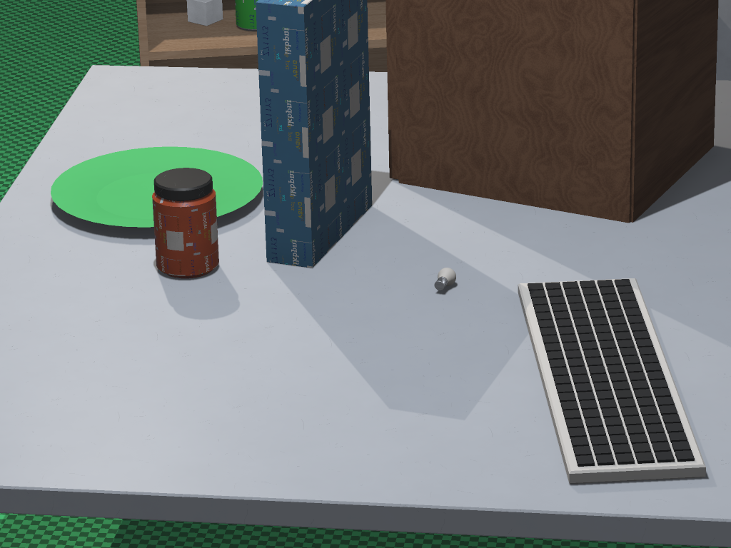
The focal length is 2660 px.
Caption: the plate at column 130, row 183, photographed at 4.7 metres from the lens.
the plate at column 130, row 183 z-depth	4.7 metres
